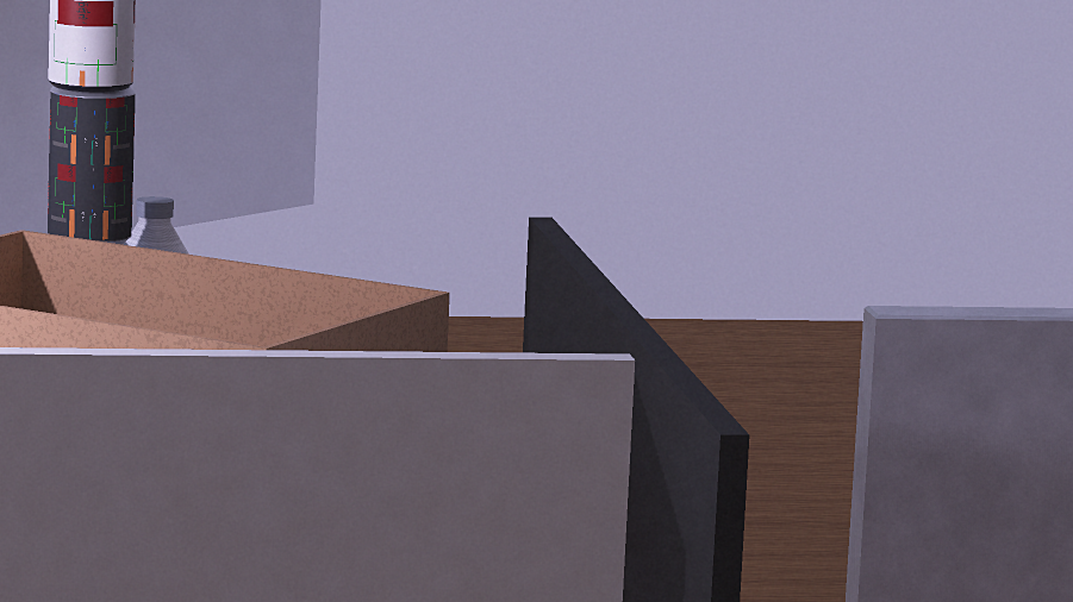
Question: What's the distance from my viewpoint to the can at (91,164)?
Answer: 3.55 m.

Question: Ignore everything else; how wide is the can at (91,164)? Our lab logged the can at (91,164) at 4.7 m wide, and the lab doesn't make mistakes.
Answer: It looks closer to 0.06 m, so I'd double-check that 4.7 m.

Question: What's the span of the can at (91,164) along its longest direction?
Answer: 0.12 m.

